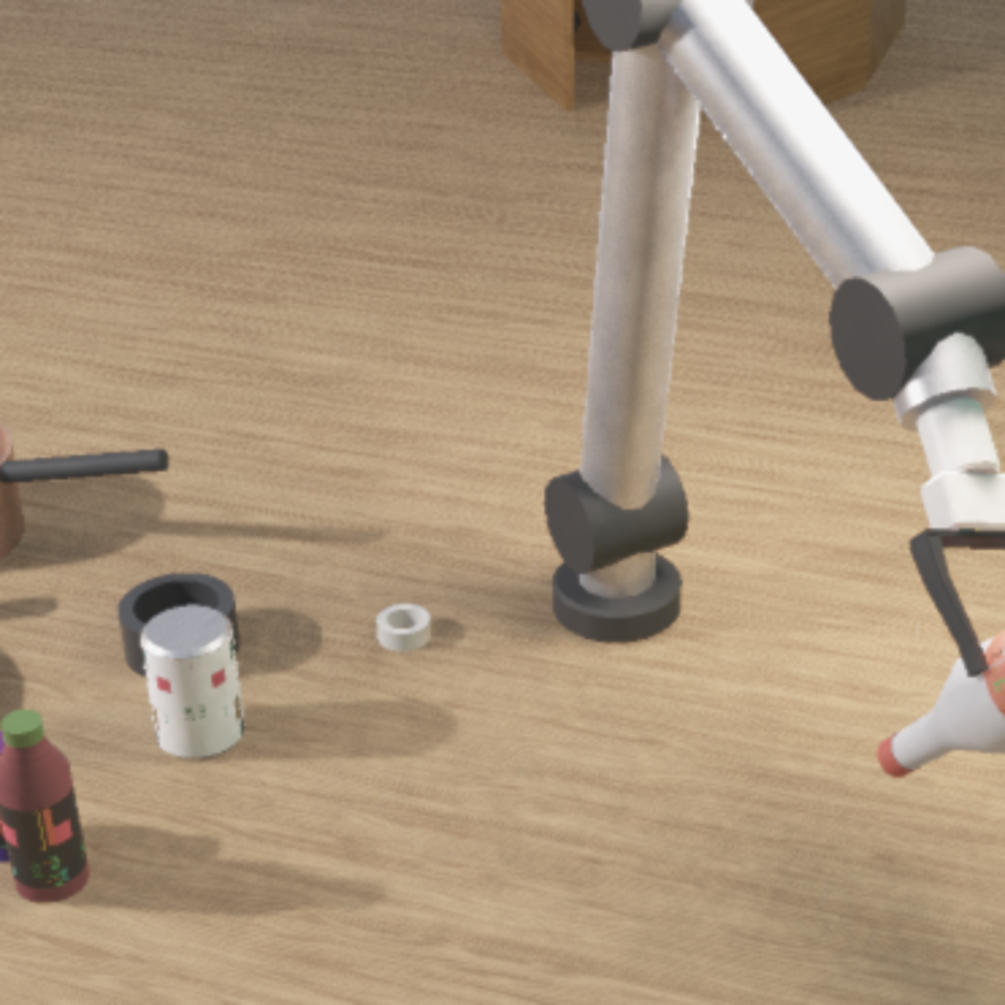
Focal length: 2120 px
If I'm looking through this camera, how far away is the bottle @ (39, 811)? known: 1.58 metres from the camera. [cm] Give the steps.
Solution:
Distance = 158.0 cm (as stated)
Answer: 158.0 cm
